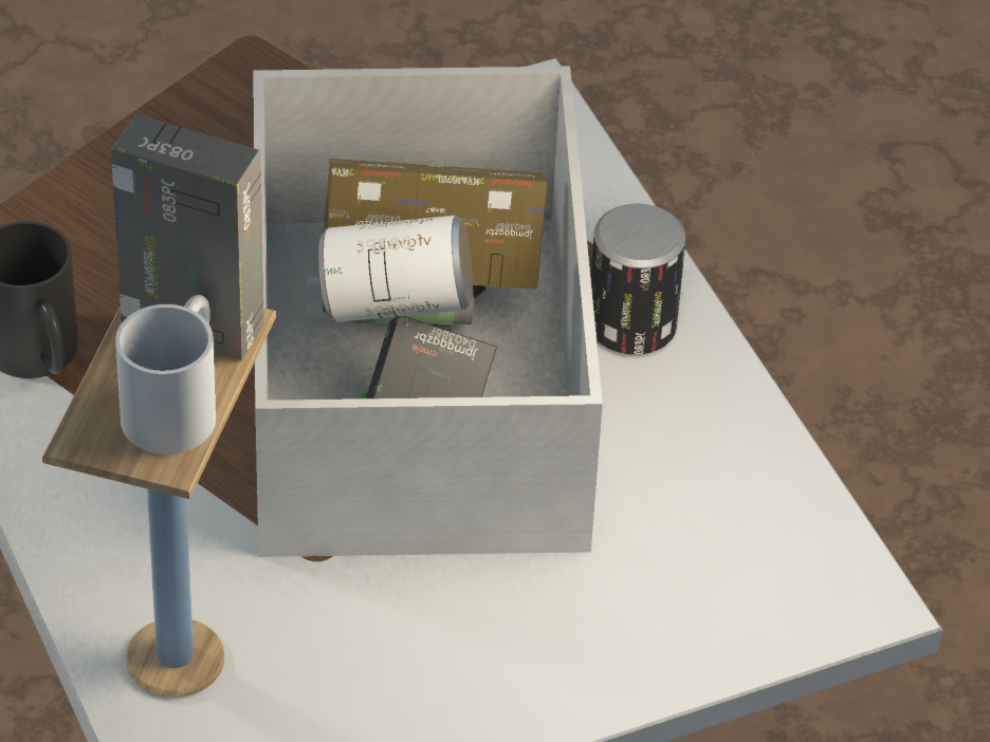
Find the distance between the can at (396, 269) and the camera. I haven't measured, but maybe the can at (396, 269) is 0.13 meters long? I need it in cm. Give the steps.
Actual span ≈ 11.8 cm
Edges: (319, 276), (471, 261)
Apparent span = √((471 − 319)² + (276 − 261)²) = 153 px
Focal length ≈ 3630 px
Distance = focal length × actual span / apparent span = 3630 × 11.8 / 153 = 280.0 cm
